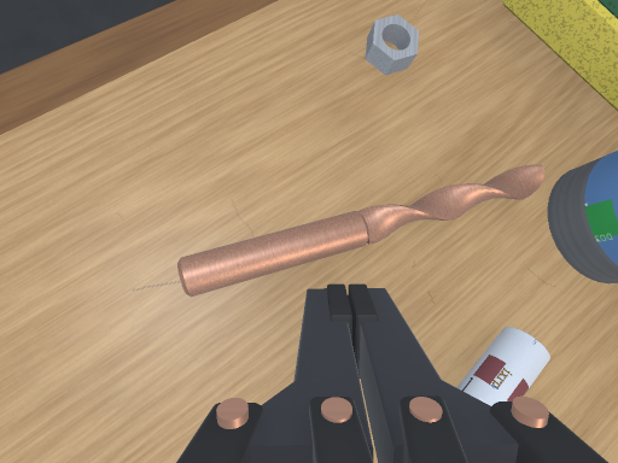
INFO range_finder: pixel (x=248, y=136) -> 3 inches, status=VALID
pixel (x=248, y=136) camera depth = 3 inches.
